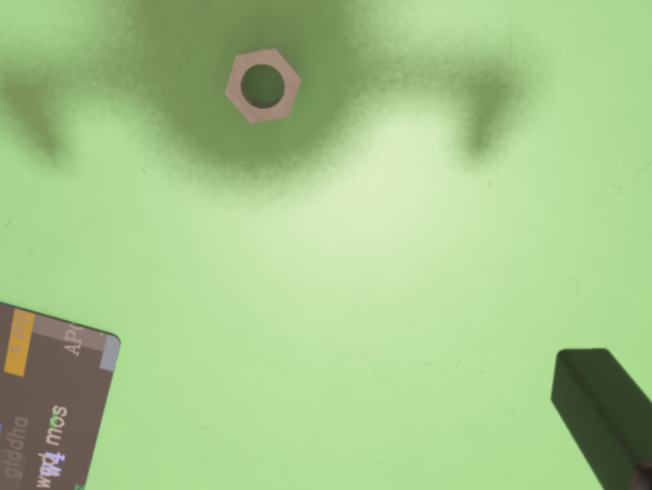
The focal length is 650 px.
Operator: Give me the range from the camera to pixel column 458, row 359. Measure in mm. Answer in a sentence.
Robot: Measured from the camera, pixel column 458, row 359 is 192 mm away.
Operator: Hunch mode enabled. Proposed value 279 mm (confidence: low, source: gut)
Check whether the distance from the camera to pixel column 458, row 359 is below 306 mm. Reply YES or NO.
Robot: YES
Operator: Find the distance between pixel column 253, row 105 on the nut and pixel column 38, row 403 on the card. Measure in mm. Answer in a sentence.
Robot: As the crow flies, pixel column 253, row 105 on the nut to pixel column 38, row 403 on the card is 115 mm.
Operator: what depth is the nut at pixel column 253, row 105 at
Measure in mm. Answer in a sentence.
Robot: Relative to the camera, the nut at pixel column 253, row 105 sits at a depth of 156 mm.
